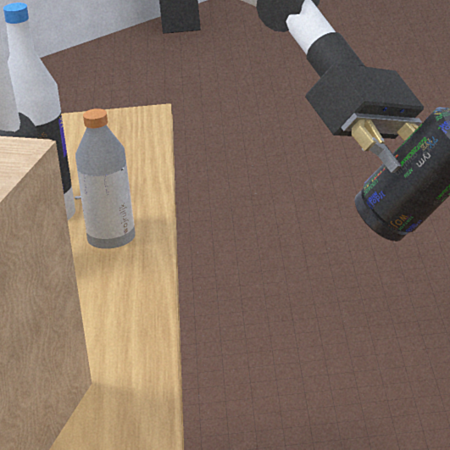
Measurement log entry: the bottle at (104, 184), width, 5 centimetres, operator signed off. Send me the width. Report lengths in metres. 0.05 metres.
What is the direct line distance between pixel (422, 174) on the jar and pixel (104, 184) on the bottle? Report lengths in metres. 0.41 metres.
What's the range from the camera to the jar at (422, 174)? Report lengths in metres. 1.15 metres.
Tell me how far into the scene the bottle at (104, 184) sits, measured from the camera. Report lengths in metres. 1.44 metres.
